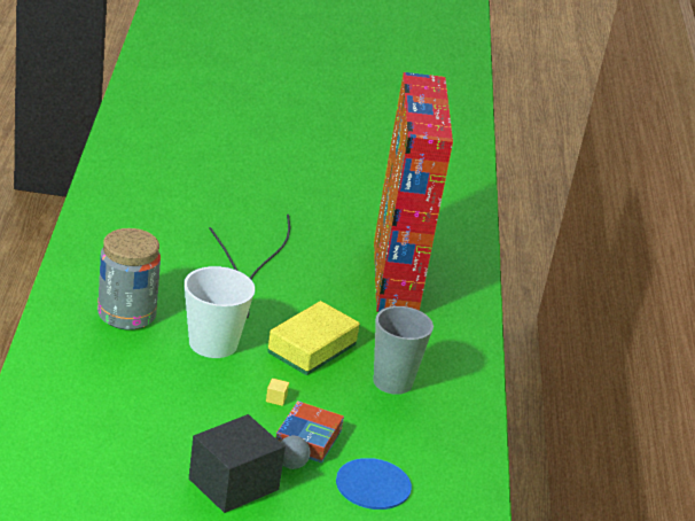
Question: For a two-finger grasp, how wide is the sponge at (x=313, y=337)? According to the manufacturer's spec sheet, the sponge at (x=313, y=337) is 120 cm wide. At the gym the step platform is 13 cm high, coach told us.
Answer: I think there's been a mix-up: it looks like 7 cm, not 120 cm.

